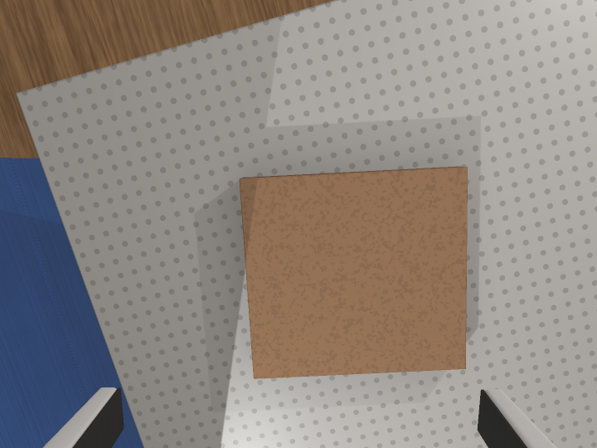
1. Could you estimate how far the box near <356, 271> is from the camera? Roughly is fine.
about 15 inches
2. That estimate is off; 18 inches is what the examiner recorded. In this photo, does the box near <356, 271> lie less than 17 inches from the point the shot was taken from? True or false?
false
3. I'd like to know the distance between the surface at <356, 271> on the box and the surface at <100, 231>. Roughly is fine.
about 12 inches
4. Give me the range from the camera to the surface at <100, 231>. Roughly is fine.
about 19 inches
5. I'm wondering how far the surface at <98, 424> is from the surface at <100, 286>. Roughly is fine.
about 17 inches
